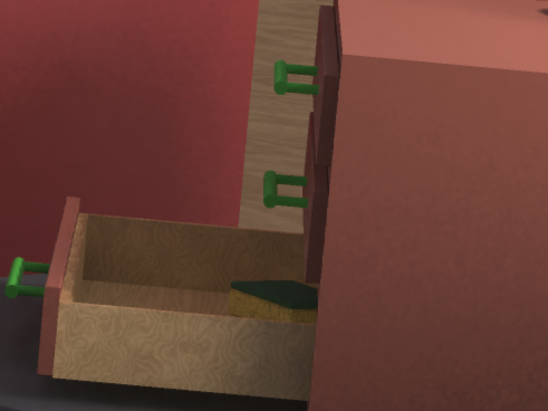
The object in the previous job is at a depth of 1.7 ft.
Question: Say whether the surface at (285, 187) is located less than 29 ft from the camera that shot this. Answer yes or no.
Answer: yes

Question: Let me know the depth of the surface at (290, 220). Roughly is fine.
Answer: 25 ft

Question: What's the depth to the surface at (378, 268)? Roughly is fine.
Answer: 15 ft

